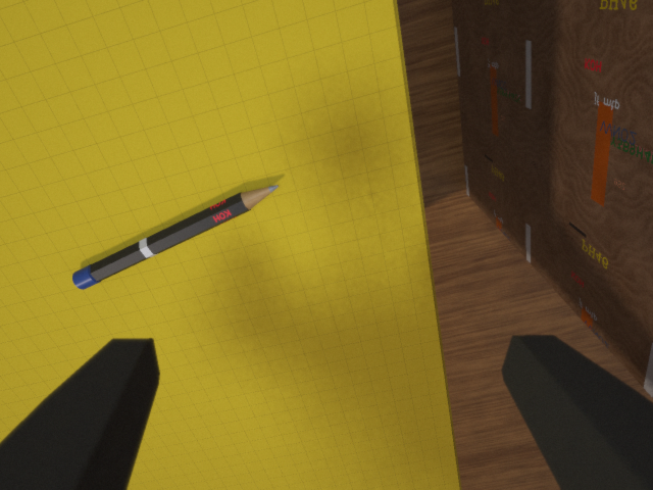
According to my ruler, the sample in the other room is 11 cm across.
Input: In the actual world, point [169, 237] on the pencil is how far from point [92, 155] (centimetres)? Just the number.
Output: 5
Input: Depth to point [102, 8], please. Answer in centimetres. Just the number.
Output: 16
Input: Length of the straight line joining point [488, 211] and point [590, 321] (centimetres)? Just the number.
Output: 33
